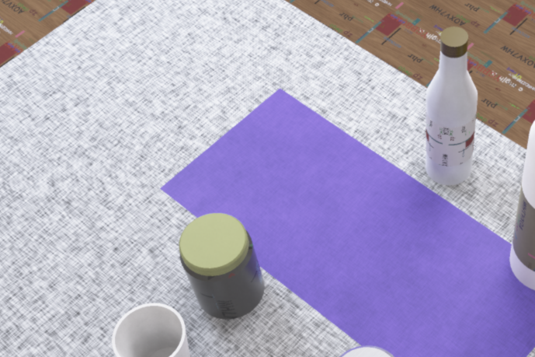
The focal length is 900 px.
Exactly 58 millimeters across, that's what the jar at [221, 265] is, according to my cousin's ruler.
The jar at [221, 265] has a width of 58 millimeters.
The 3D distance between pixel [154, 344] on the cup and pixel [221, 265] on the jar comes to 107 millimeters.
